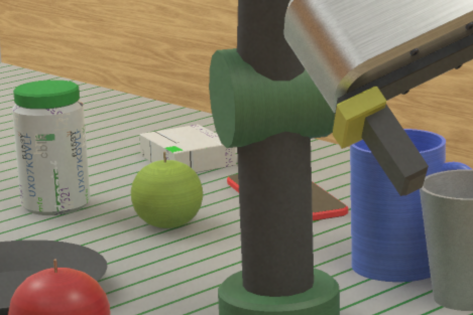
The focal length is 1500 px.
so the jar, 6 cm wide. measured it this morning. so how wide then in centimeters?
6 cm

